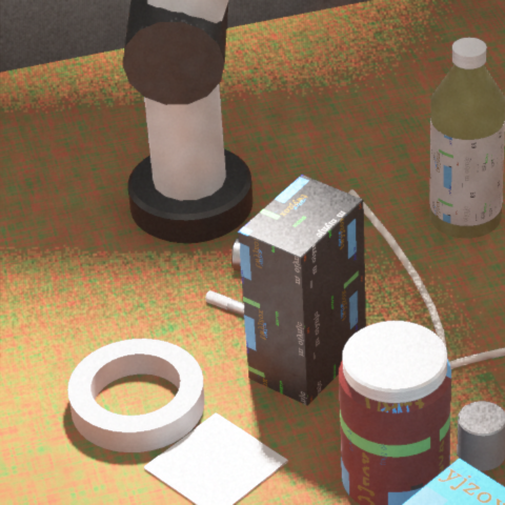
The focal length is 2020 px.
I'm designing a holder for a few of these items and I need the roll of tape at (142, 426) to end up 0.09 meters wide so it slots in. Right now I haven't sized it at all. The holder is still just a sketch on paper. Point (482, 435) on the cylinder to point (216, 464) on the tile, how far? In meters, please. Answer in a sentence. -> The distance is about 0.22 meters.
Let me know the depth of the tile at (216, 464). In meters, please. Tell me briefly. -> About 1.65 meters.
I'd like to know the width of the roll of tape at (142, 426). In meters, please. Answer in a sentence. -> My estimate is 0.11 meters.
